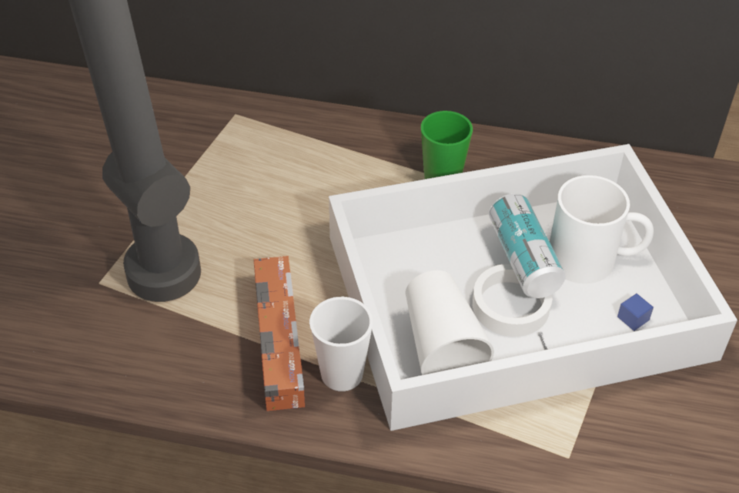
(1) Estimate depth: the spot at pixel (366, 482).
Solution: 6.7ft.
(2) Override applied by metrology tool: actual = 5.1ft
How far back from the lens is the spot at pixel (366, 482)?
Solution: 5.1ft.
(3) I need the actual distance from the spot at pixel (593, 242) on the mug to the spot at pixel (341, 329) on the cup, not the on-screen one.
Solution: 0.8ft.
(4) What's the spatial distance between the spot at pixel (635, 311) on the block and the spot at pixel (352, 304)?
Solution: 0.8ft.
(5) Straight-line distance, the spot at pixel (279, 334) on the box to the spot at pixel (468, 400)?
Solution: 0.6ft.
